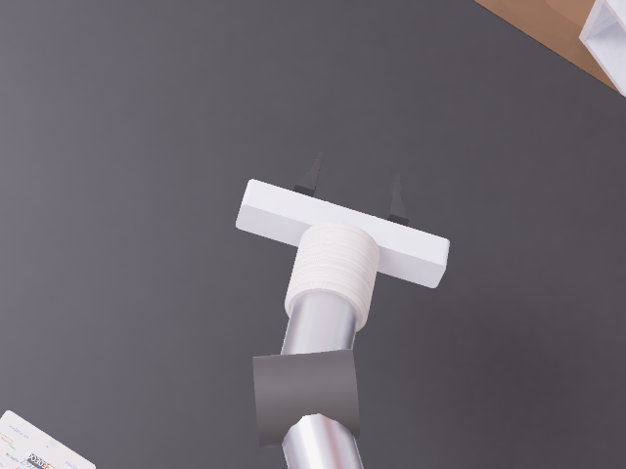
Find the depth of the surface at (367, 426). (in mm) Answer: Approx. 1172 millimeters.
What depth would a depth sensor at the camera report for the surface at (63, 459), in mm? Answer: Approx. 1164 millimeters.
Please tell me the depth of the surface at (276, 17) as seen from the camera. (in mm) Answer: Approx. 1263 millimeters.
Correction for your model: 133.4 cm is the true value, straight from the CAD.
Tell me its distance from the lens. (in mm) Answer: 1334 millimeters.
